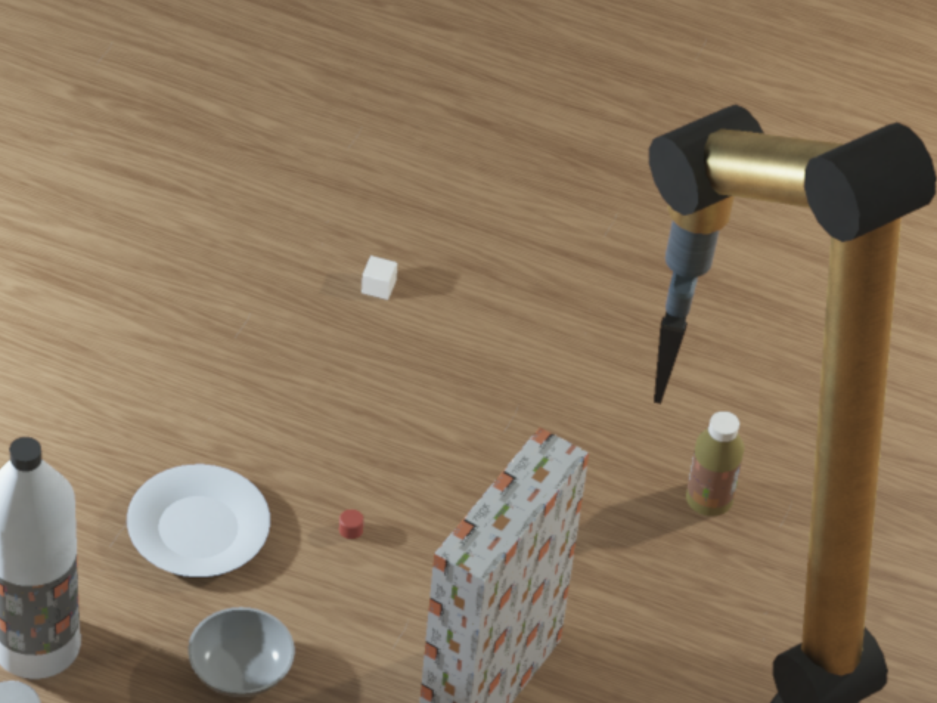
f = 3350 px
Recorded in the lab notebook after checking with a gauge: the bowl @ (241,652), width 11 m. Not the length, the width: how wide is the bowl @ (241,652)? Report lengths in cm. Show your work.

11 m can't be right, so I'll go by the picture.
Distance ≈ 338.8 cm
Endpoints: (189, 652), (292, 652)
Apparent span = 292 - 189 = 103 px
Actual span = distance × apparent span / focal length = 338.8 × 103 / 3350 = 10.4 cm
